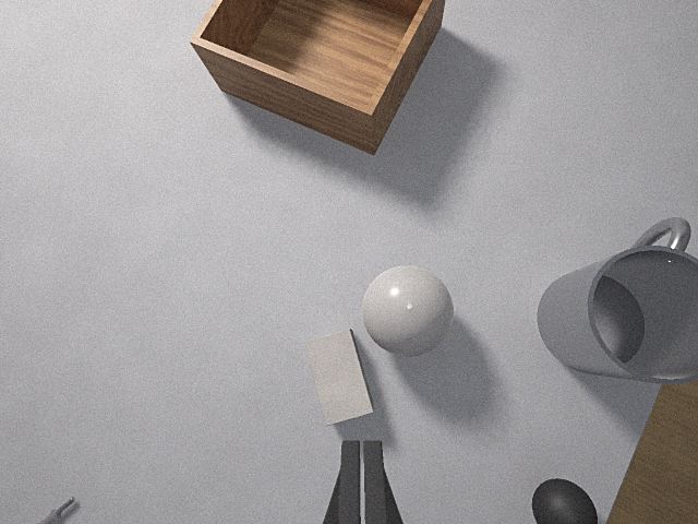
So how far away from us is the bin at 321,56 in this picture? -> 15.4in
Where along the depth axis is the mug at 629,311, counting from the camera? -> 12.6in
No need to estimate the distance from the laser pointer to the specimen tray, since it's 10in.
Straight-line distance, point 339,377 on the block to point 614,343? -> 8.3in
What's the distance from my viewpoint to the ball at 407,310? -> 10.8in
